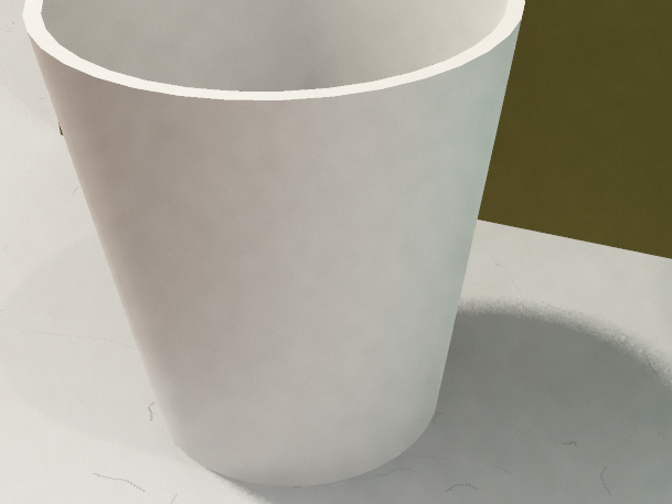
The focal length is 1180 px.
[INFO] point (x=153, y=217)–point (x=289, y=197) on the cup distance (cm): 2.5
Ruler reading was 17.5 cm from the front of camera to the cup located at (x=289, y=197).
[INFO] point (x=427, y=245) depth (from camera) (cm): 19.3
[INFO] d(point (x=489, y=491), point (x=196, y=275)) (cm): 7.1
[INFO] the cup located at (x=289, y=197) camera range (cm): 17.5
